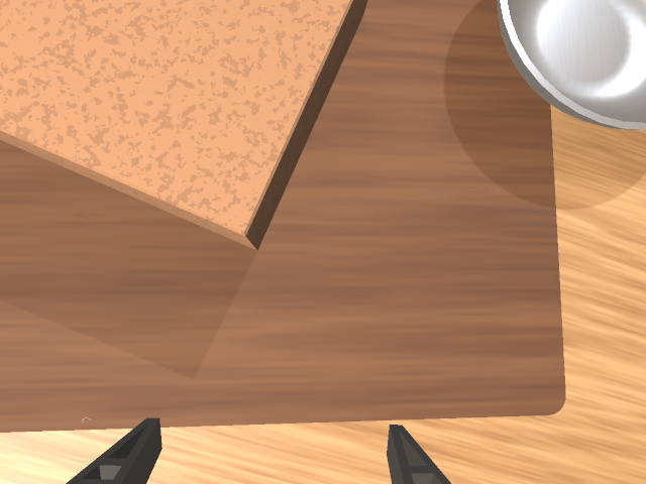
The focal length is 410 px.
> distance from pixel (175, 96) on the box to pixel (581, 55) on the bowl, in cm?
18.5 centimetres
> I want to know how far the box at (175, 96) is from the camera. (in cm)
11.8 centimetres
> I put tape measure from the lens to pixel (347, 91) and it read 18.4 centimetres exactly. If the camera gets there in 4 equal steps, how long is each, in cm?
4.6 centimetres
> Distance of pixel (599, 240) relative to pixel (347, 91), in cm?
13.4 centimetres
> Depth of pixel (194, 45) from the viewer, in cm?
12 centimetres
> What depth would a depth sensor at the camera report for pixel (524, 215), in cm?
18.6 centimetres
